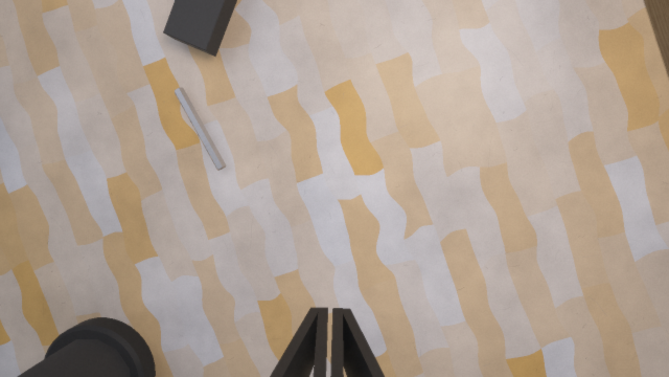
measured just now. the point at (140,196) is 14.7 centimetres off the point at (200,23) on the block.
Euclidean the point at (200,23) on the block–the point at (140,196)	14.7 centimetres
